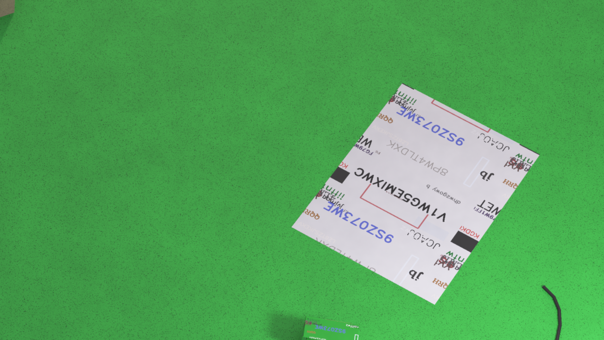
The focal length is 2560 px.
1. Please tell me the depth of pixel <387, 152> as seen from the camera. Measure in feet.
11 ft
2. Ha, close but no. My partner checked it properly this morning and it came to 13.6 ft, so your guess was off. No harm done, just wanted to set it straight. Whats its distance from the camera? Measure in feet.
13.6 ft
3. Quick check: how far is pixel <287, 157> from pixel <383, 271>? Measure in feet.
0.9 ft
